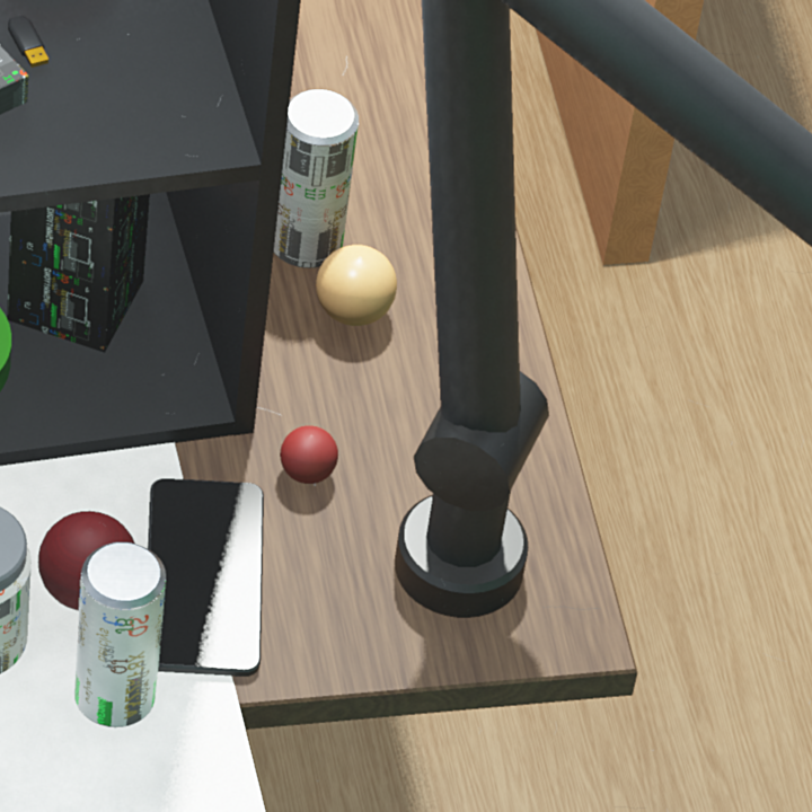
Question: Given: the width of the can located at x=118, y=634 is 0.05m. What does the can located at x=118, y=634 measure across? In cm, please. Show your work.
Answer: True size ≈ 5.0 cm (your figure)
No estimate is needed, so the answer is 5.0 cm.
